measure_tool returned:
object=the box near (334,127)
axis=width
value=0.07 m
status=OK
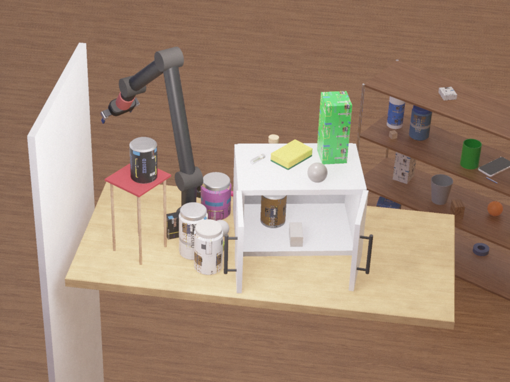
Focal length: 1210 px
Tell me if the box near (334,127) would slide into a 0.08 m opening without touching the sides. Yes
